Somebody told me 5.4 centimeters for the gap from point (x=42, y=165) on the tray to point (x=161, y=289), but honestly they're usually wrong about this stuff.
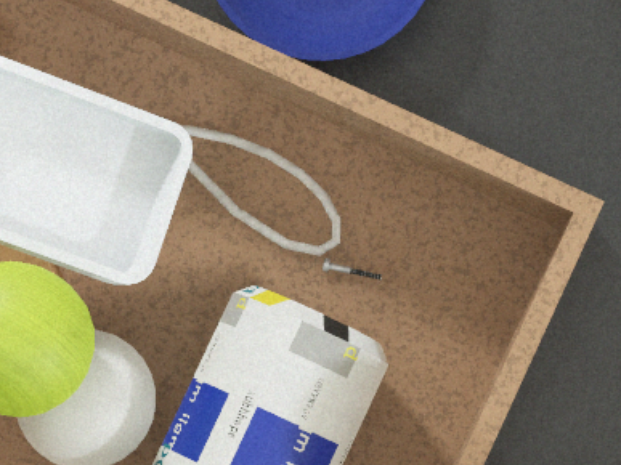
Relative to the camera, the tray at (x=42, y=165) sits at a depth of 117.3 centimeters.
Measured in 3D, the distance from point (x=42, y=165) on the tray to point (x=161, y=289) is 8.7 centimeters.
